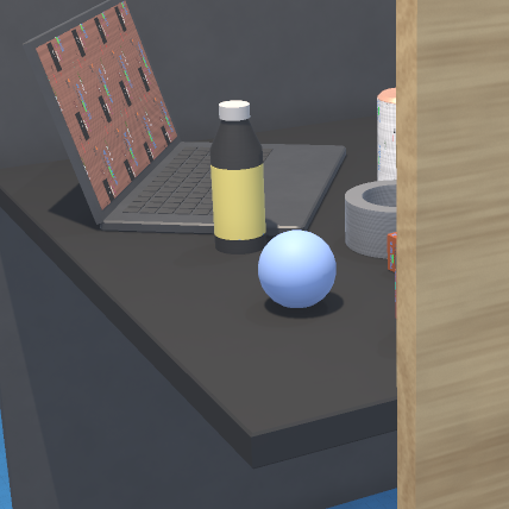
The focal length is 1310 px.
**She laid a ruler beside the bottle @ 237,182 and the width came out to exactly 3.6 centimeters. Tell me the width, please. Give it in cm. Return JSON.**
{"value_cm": 3.6}

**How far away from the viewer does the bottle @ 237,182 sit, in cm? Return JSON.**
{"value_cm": 92.3}

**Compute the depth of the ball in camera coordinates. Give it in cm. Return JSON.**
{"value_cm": 81.6}

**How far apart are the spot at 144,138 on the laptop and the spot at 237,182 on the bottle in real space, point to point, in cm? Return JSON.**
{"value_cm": 22.2}

